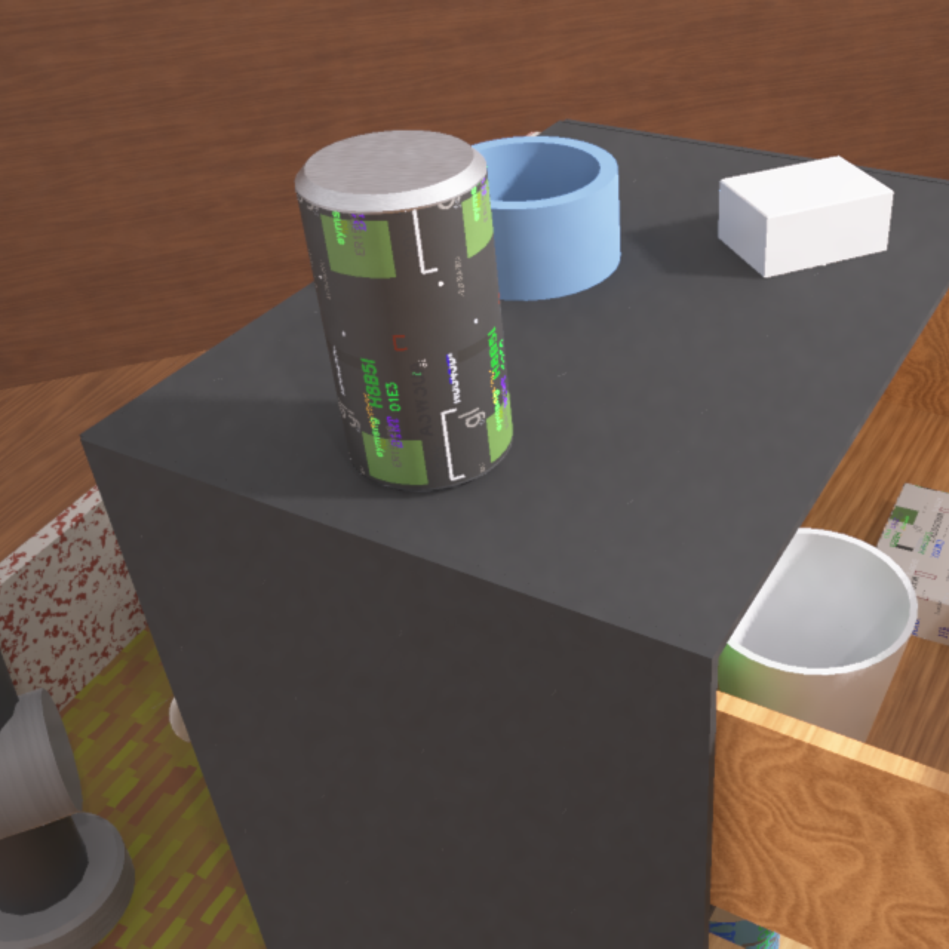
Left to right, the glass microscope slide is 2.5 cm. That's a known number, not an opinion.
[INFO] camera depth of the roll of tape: 55.7 cm
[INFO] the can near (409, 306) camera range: 40.2 cm
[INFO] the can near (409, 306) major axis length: 13.2 cm
